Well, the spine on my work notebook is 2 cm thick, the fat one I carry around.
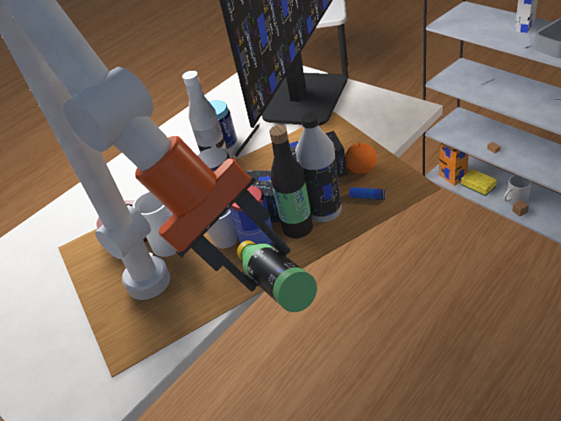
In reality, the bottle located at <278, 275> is 4.9 cm wide.
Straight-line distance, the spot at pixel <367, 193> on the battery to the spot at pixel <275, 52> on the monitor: 36.3 cm.
